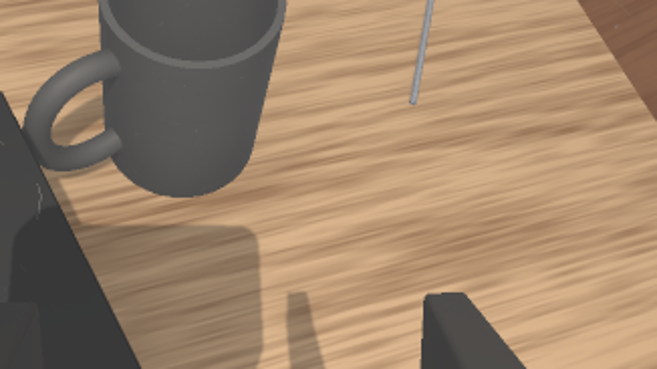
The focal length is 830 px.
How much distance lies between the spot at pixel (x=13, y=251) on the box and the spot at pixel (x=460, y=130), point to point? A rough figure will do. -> around 23 cm
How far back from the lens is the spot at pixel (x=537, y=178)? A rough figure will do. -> around 39 cm
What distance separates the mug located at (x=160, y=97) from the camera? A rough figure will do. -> around 28 cm
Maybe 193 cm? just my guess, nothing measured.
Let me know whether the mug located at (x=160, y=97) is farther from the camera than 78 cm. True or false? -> false
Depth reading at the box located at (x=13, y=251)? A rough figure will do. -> around 23 cm
